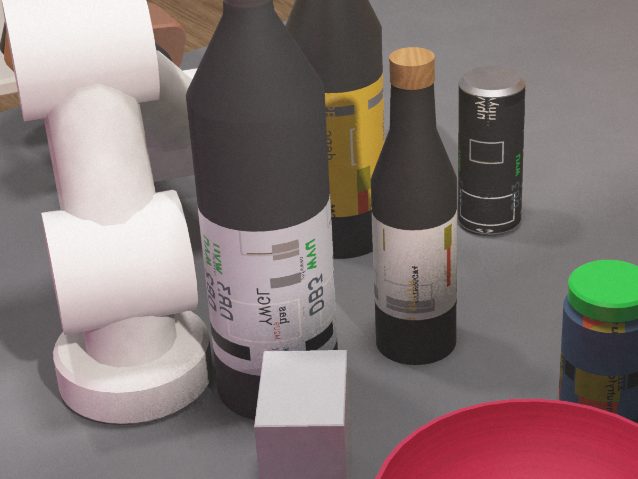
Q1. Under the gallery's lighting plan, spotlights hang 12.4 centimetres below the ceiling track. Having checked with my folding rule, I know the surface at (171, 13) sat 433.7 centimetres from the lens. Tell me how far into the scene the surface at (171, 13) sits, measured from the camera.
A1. 433.7 centimetres.

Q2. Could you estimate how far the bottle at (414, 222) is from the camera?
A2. 113.2 centimetres.

